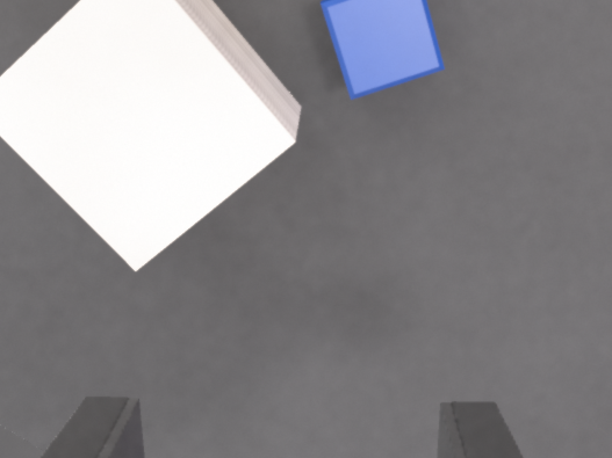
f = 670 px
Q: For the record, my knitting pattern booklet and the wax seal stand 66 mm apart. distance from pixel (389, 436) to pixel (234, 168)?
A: 128 mm
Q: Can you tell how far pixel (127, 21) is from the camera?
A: 146 mm
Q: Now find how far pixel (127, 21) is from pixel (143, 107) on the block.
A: 19 mm
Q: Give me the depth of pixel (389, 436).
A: 238 mm
